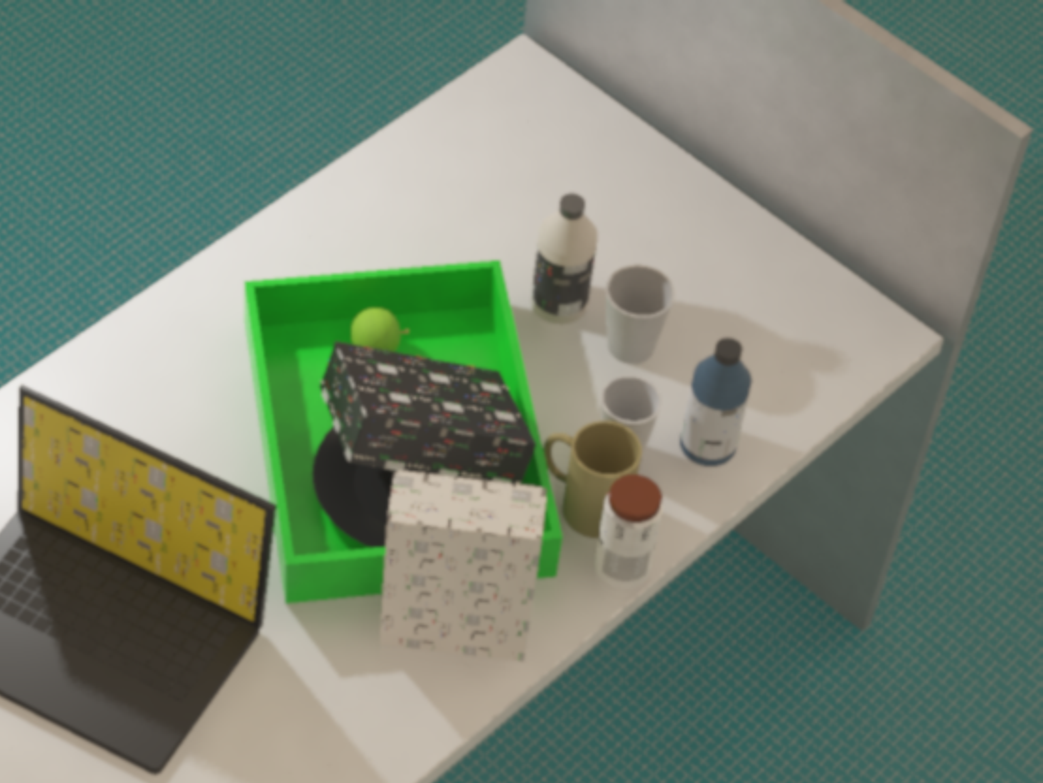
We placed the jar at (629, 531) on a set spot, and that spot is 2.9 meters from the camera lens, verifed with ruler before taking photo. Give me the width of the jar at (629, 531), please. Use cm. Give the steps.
Depth = 290.0 cm (given)
Edges: (600, 526), (656, 536)
Size in the image = √((656 − 600)² + (536 − 526)²) = 57 px
Focal length ≈ 2670 px
Actual size = depth × size in the image ÷ focal length = 290.0 × 57 ÷ 2670 = 6.2 cm
